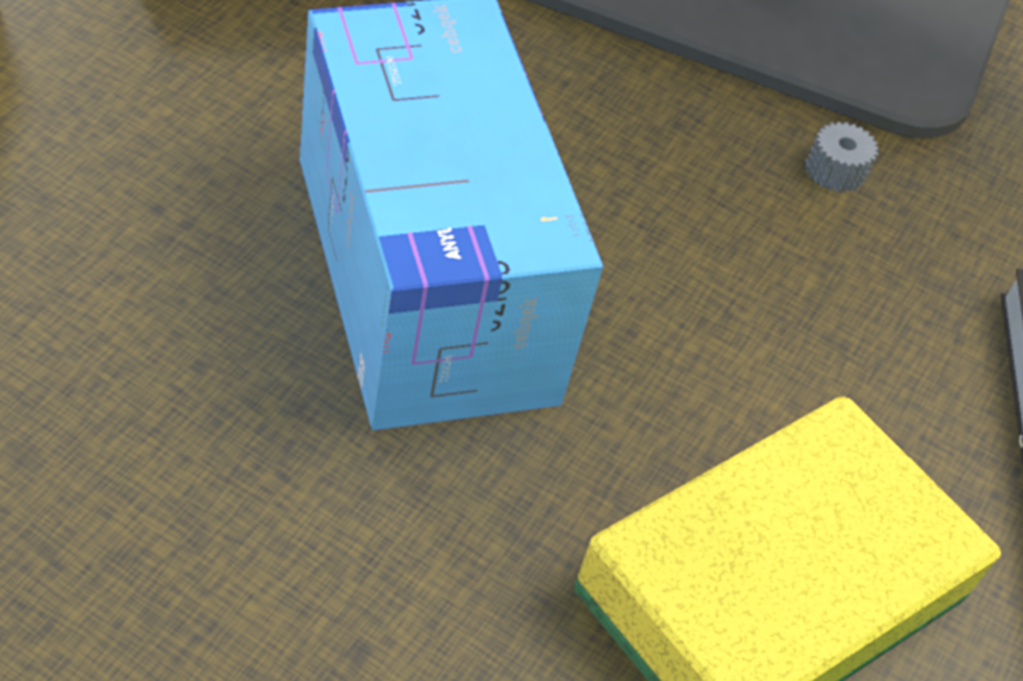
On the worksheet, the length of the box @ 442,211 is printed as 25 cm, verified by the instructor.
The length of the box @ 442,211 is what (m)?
0.25 metres
